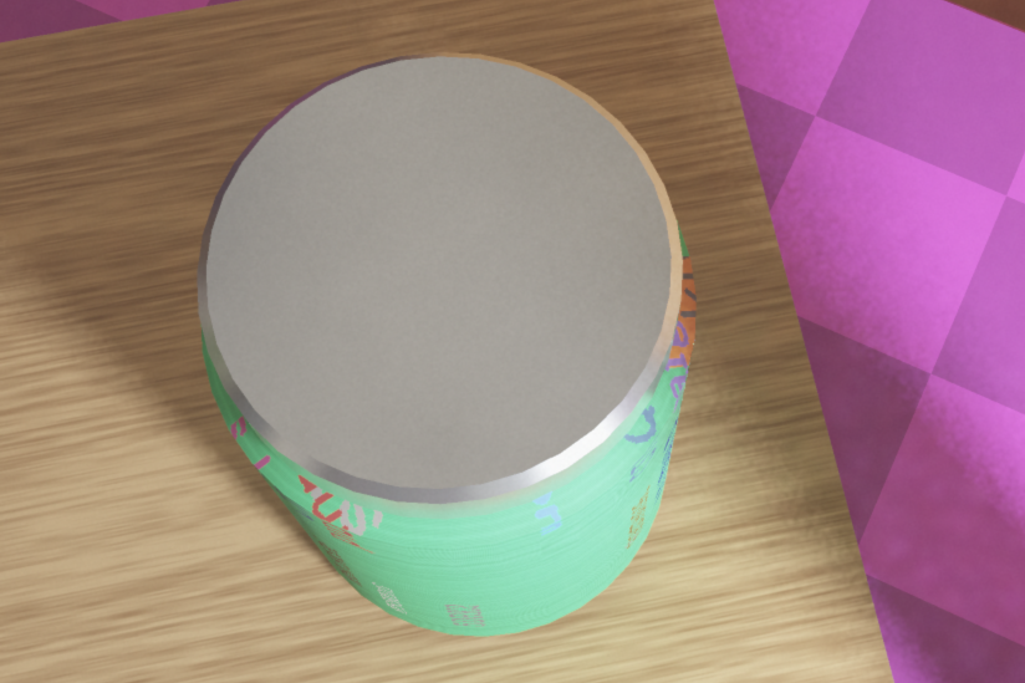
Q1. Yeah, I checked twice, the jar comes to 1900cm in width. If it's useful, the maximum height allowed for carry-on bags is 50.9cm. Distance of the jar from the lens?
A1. 25.7cm.

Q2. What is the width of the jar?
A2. That 1900cm doesn't fit this picture. I'd estimate 8.5cm.

